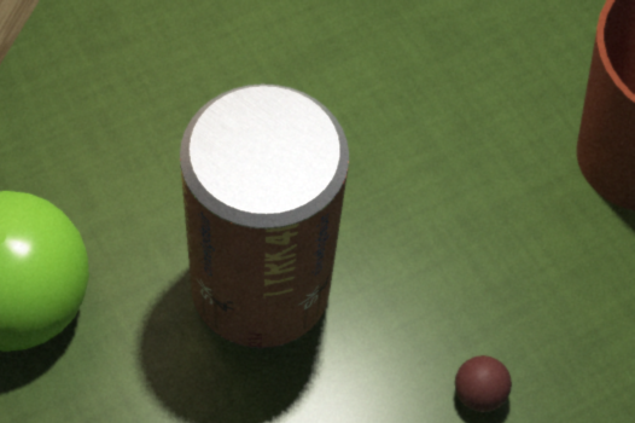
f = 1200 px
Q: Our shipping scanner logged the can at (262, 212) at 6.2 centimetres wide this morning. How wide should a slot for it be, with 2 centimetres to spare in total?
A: 8.2 centimetres
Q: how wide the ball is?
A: 2.4 centimetres
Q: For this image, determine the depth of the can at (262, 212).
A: 44.8 centimetres
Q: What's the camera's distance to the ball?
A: 52.3 centimetres
